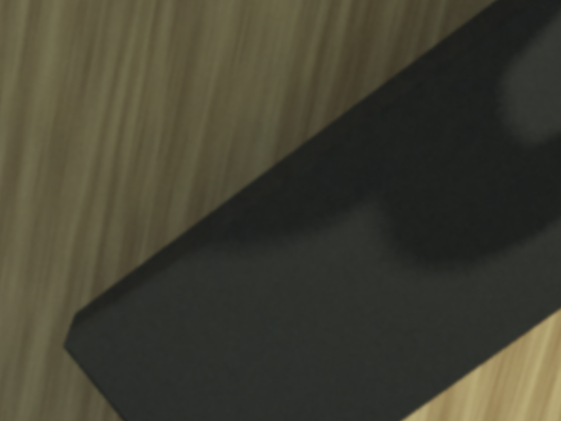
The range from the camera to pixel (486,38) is 0.111 m.
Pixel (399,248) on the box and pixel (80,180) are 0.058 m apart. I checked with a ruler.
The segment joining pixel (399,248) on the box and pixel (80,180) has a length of 0.058 m.
